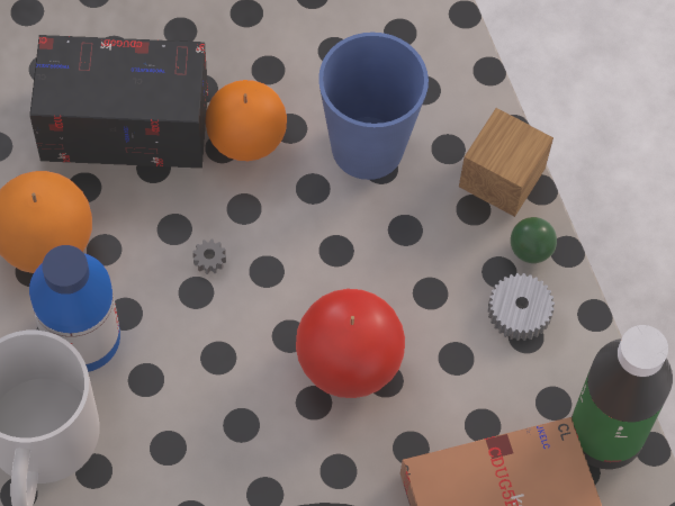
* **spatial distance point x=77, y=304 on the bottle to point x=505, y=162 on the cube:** 0.33 m
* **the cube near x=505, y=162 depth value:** 1.41 m
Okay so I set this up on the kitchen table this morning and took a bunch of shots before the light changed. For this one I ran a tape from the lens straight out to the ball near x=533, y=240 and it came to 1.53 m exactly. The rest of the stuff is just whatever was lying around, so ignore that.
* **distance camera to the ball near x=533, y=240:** 1.53 m
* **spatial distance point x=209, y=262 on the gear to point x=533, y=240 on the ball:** 0.26 m
